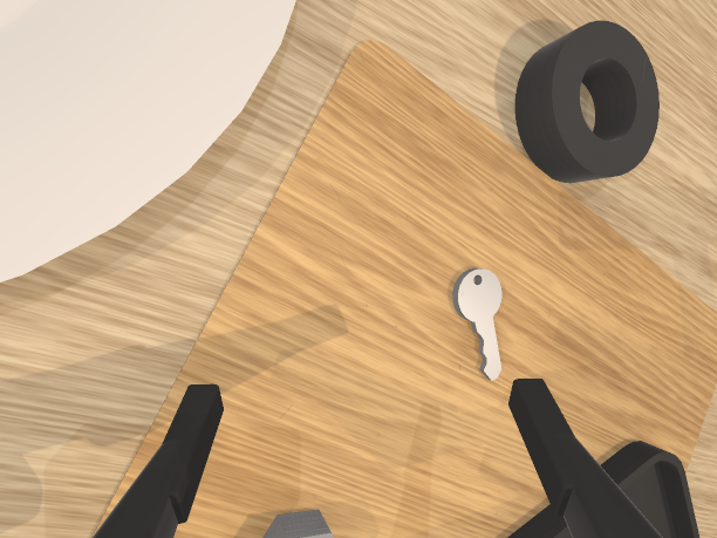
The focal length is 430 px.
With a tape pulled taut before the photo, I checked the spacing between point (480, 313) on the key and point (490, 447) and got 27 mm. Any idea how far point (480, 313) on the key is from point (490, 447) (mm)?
27 mm

